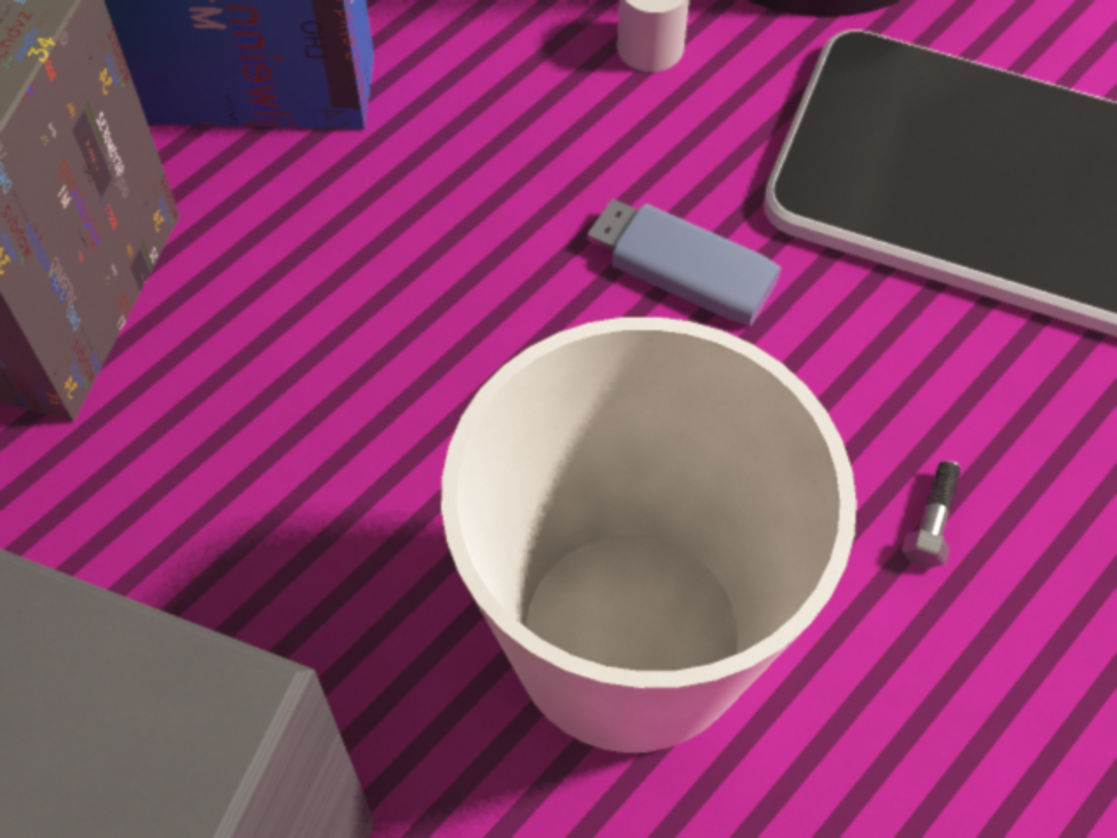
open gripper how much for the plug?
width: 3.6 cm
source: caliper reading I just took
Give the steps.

Real size ≈ 3.6 cm, as given
There's nothing to calculate: the width is 3.6 cm.
